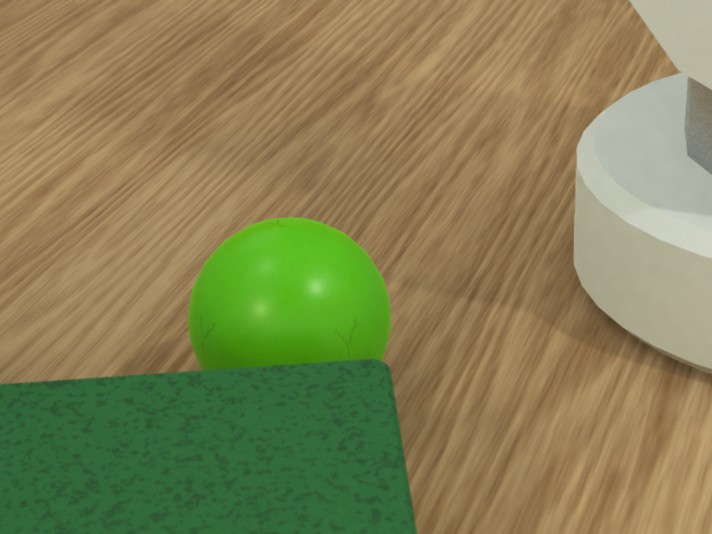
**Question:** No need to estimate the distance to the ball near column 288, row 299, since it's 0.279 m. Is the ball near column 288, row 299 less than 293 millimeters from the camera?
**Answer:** yes

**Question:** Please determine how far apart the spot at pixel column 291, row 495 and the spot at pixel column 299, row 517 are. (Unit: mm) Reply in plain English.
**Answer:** The Euclidean distance from the spot at pixel column 291, row 495 to the spot at pixel column 299, row 517 measures 6 millimeters.

